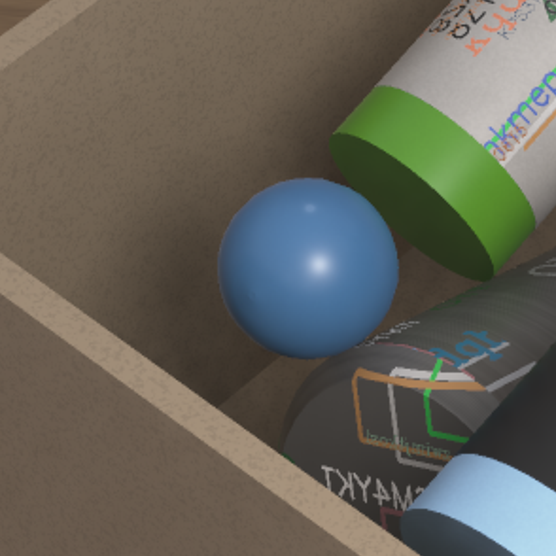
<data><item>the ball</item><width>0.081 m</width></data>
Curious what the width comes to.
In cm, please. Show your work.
Physical size = 8.1 cm (as stated)
There's nothing to calculate: the width is 8.1 cm.
